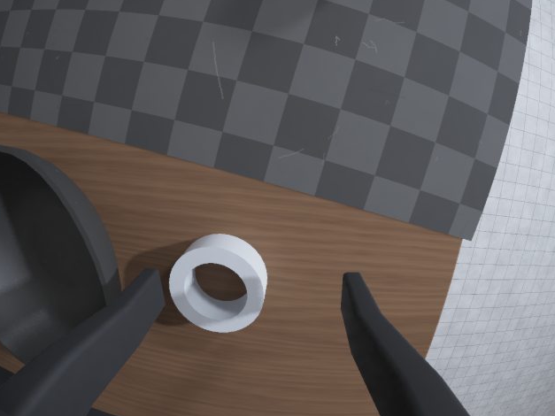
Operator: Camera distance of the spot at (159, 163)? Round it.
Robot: 16 cm
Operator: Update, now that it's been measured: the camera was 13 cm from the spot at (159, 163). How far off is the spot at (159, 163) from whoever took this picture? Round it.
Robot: 13 cm
